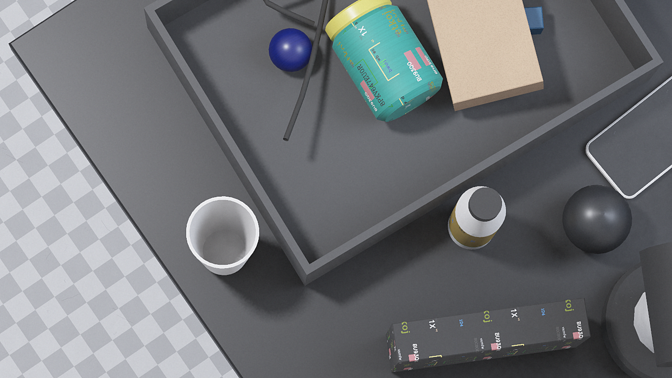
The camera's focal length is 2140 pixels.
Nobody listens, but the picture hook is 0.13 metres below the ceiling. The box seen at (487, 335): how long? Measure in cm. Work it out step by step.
Distance from the camera ≈ 199.3 cm
Opposite edges: (388, 348), (588, 321)
Size in pixels = √((588 − 388)² + (348 − 321)²) = 202 px
Physical size = distance from the camera × size in pixels ÷ focal length = 199.3 × 202 ÷ 2140 = 18.8 cm
